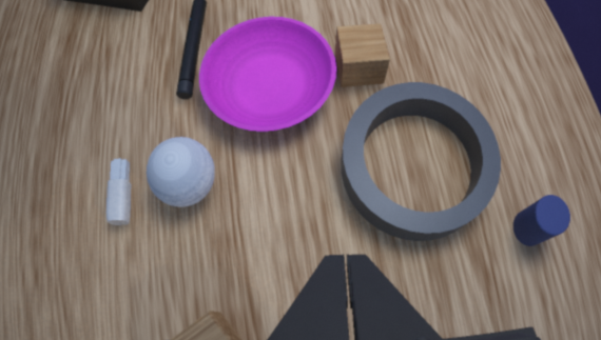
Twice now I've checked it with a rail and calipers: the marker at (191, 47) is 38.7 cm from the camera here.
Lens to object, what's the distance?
38.7 cm
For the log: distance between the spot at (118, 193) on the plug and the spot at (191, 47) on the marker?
15.3 cm
